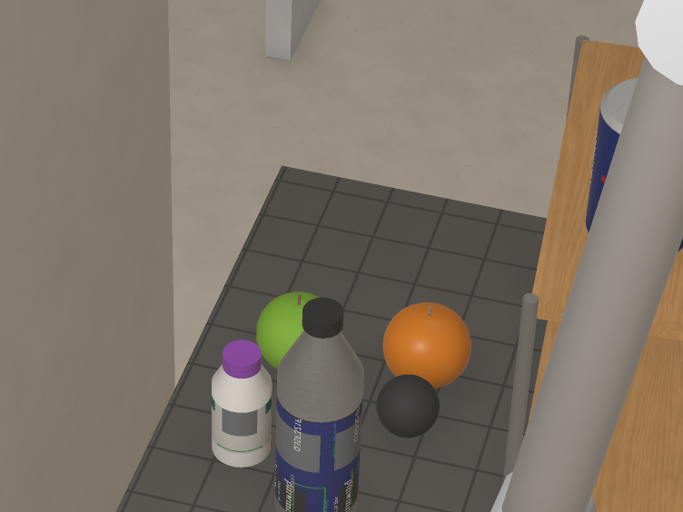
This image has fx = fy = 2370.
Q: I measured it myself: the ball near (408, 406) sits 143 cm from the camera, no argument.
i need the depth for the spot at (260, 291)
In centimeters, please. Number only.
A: 155
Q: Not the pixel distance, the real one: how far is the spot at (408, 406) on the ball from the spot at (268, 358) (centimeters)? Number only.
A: 10
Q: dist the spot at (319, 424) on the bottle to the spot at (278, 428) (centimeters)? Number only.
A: 4
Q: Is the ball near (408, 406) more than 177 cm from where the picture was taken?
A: No
